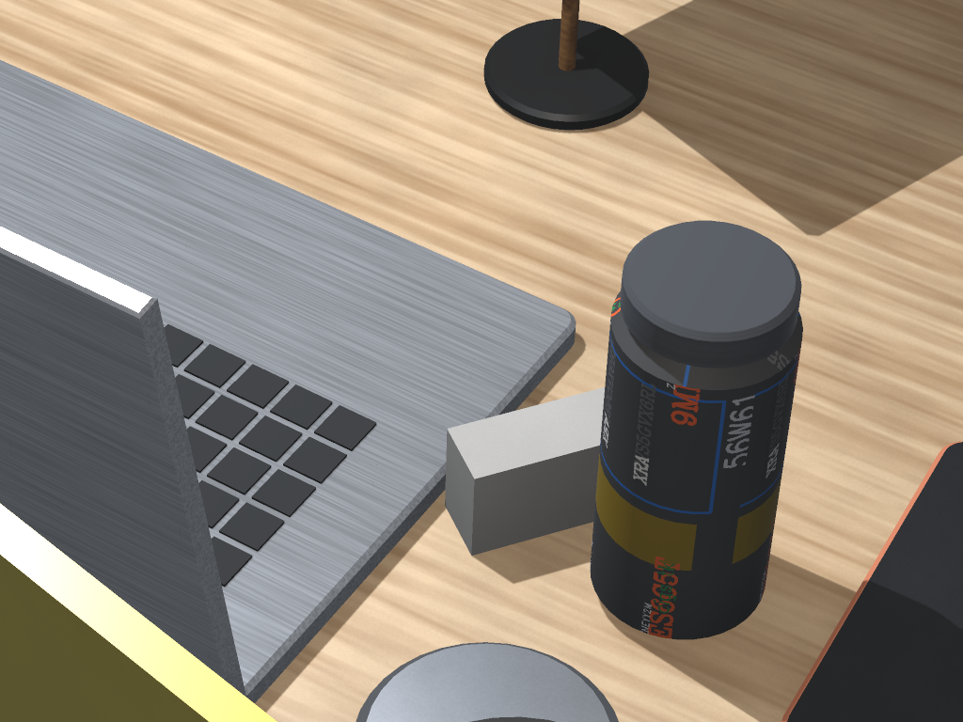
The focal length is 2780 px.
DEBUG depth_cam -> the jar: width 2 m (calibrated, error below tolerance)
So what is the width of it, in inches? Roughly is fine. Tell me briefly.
I think there's been a mix-up: it looks like 2 in, not 2 m.
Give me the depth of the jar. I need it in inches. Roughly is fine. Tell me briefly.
It's roughly 34 in from the lens.
